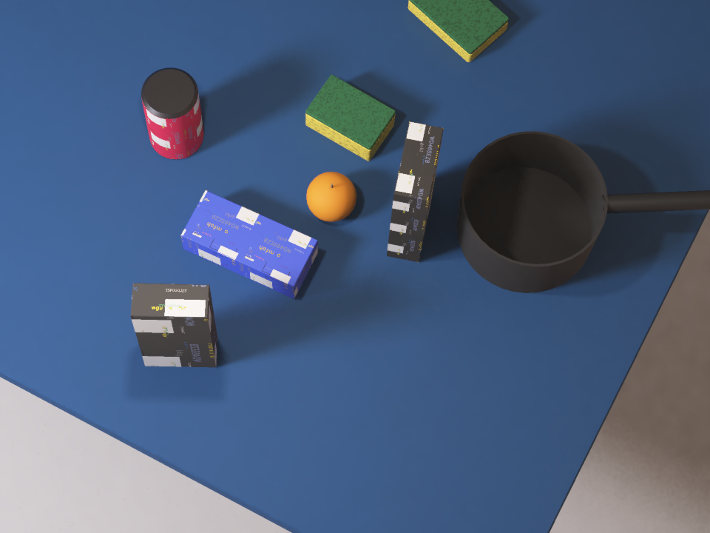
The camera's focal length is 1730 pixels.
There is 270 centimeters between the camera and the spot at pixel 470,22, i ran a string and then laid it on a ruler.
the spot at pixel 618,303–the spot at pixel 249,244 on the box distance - 56 centimeters.
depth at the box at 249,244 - 254 centimeters.
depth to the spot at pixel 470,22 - 270 centimeters.
